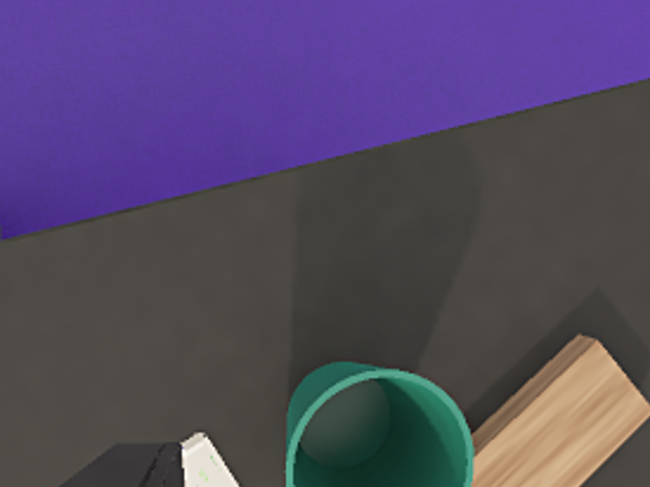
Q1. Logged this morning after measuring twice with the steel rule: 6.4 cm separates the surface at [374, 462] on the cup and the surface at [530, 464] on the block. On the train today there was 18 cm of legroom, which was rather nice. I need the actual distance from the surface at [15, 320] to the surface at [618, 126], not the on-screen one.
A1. 26.4 cm.

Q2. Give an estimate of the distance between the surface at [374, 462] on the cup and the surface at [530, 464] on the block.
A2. 6.4 cm.

